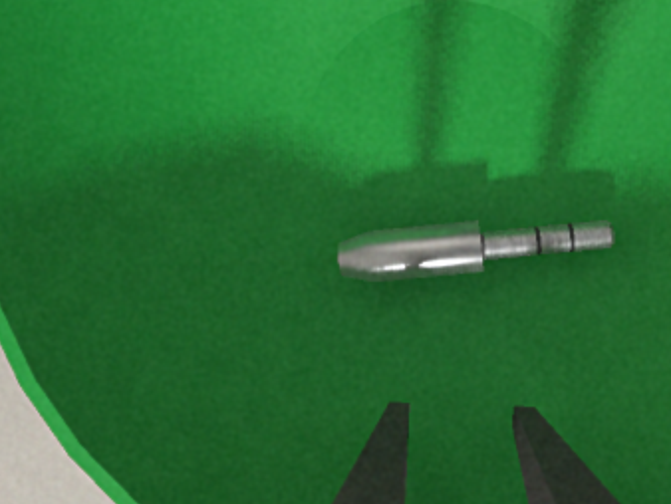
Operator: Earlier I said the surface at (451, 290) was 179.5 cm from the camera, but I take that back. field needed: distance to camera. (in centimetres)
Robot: 19.1 centimetres
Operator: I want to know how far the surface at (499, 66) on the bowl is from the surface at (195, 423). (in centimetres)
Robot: 10.3 centimetres
